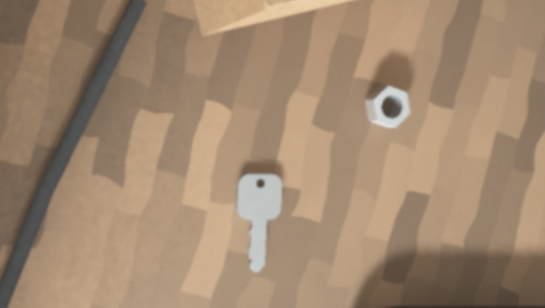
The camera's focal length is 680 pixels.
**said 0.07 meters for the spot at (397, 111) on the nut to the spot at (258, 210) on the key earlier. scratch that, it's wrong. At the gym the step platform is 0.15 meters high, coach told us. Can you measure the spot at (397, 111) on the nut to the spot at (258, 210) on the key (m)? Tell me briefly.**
About 0.076 meters.

